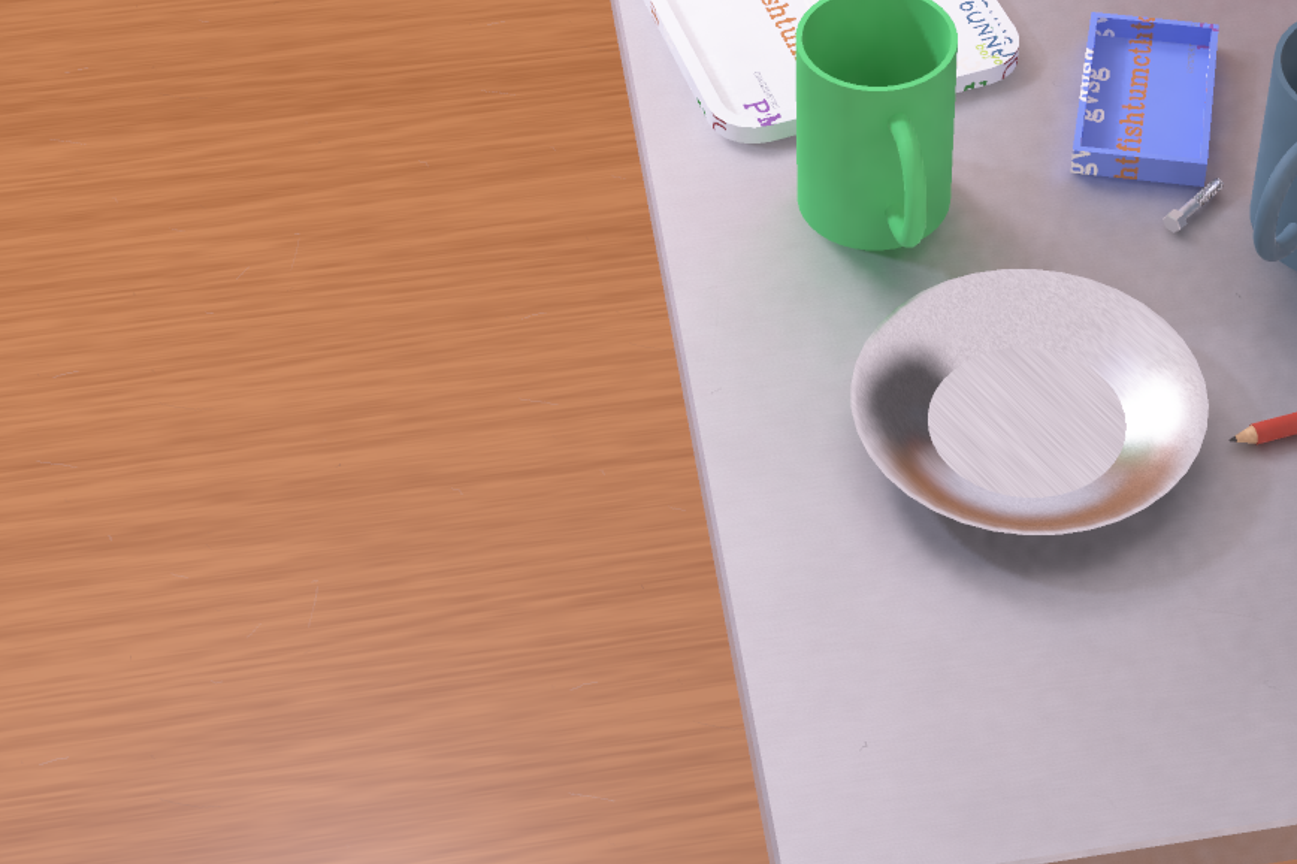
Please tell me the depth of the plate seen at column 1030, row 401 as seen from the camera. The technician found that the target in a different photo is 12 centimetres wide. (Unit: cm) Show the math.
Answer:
True span ≈ 15.6 cm
Edges: (852, 402), (1208, 402)
Apparent span = 1208 − 852 = 356 px
Focal length ≈ 2640 px
Depth = focal length × true span ÷ apparent span = 2640 × 15.6 ÷ 356 = 115.7 cm
